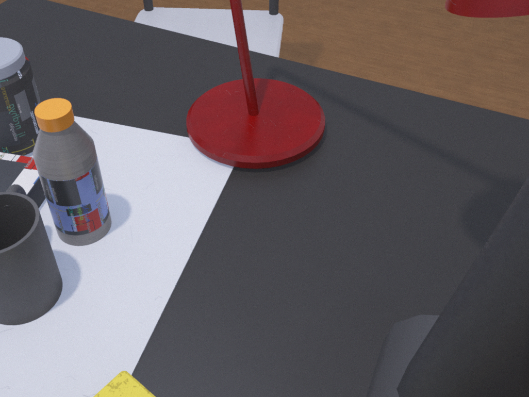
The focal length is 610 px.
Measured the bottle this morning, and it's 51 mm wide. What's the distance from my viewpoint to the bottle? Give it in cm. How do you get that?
Physical size = 5.1 cm (given)
Opposite edges: (40, 180), (98, 162)
Apparent size = √((98 - 40)² + (180 - 162)²) = 61 px
Distance = focal length · physical size / apparent size = 610 · 5.1 / 61 = 51.0 cm
